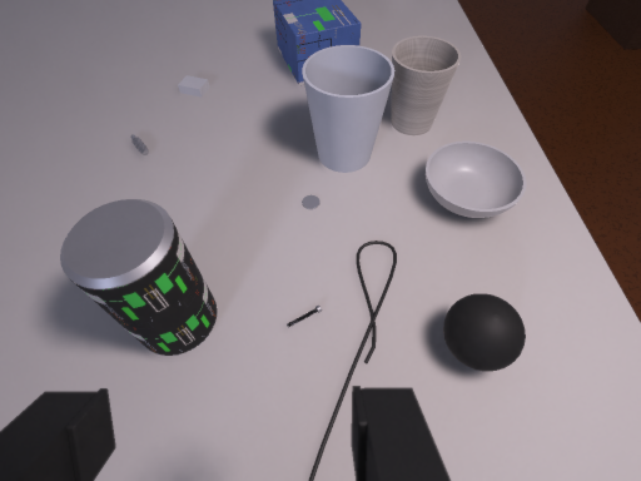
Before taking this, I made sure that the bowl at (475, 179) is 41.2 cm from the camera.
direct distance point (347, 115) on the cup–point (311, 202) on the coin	9.4 cm
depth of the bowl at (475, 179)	41.2 cm
